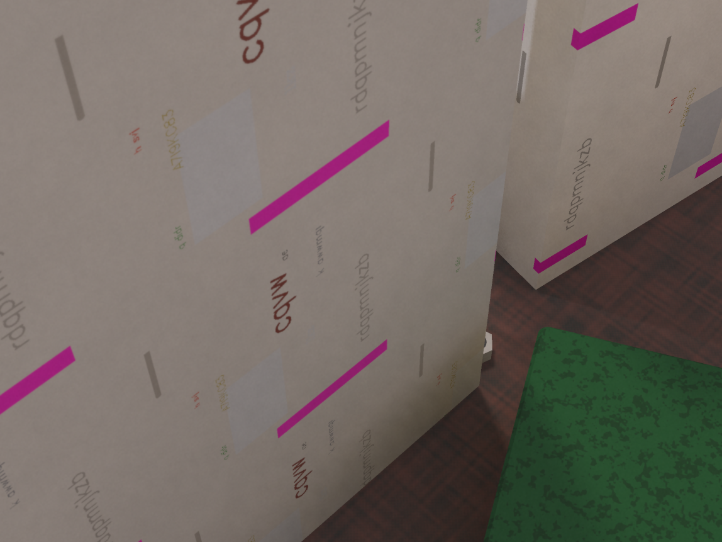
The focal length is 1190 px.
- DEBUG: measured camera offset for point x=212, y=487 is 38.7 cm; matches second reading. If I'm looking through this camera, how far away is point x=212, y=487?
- 38.7 cm
